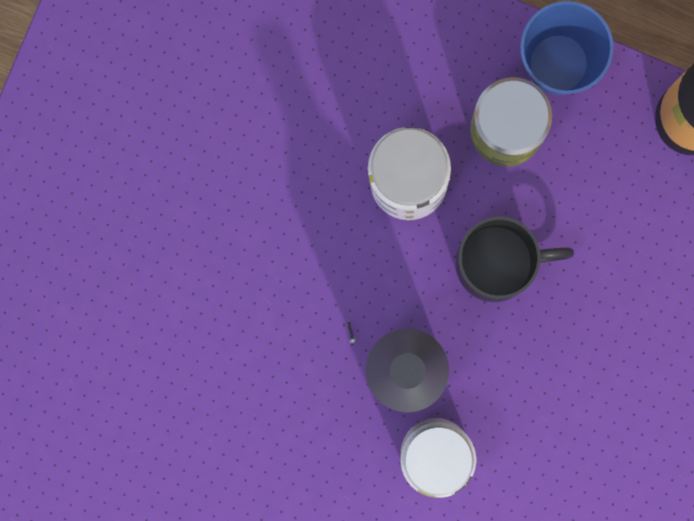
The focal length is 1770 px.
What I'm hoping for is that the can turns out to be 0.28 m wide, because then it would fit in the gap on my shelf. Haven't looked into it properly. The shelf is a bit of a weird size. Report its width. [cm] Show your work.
Depth: about 168.5 cm
Opposite edges: (475, 110), (546, 134)
Size in pixels = sqrt((546 - 475)^2 + (134 - 110)^2) = 75 px
Real size = depth * size in pixels / focal length = 168.5 * 75 / 1770 = 7.1 cm
